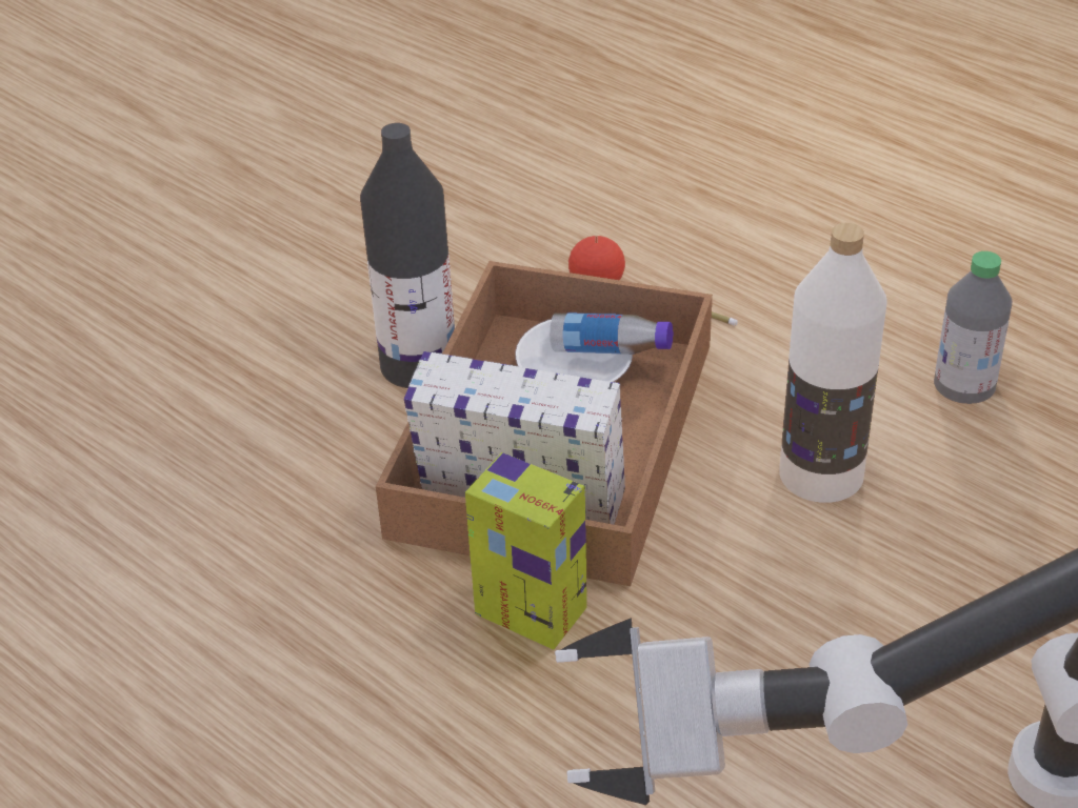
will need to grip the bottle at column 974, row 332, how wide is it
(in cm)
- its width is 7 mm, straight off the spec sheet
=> I think there's been a mix-up: it looks like 7 cm, not 7 mm.
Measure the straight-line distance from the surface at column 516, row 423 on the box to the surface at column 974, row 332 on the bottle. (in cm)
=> Approx. 52 cm.
